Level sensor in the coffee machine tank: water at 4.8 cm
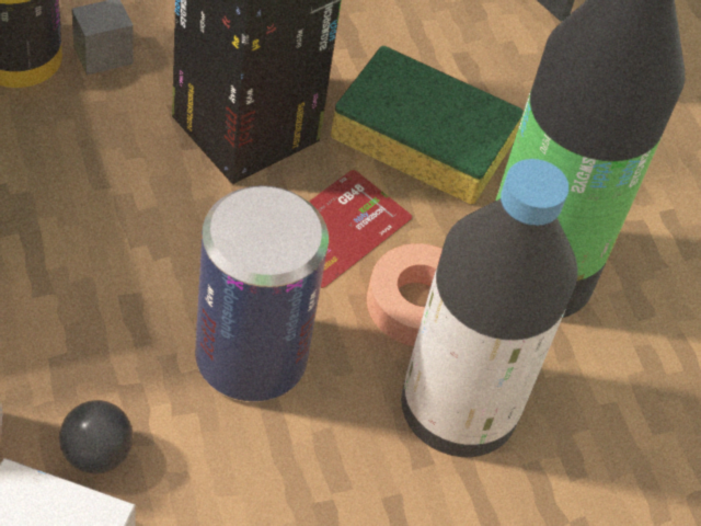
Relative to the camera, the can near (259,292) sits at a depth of 72.2 cm.
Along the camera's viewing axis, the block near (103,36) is 92.9 cm out.
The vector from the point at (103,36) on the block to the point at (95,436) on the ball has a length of 30.4 cm.
